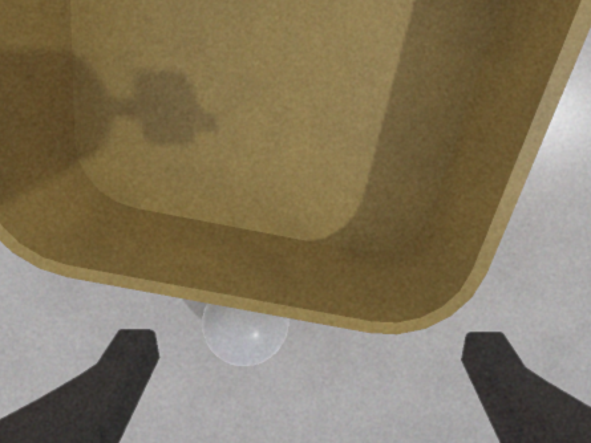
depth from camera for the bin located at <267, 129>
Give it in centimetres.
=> 25.4 cm
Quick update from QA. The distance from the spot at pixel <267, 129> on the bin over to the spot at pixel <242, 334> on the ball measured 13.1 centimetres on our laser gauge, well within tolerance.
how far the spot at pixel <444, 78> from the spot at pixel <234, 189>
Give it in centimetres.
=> 14.9 cm
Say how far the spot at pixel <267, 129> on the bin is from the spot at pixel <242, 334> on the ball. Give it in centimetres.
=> 13.1 cm
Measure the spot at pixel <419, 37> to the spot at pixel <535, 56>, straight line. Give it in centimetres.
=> 7.5 cm
